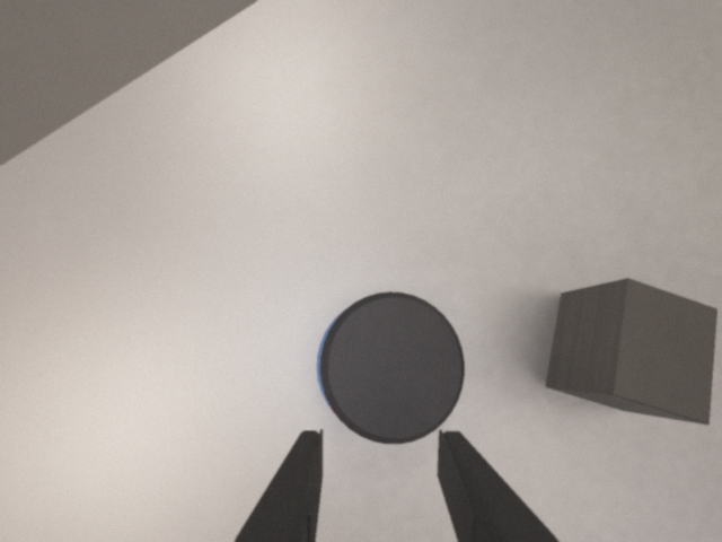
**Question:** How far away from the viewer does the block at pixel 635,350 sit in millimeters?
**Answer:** 231

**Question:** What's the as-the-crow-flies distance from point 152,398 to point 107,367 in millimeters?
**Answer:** 31

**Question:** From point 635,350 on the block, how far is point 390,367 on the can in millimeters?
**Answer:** 136

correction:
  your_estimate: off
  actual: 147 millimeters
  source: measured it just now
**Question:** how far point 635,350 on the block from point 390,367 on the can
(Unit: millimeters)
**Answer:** 147

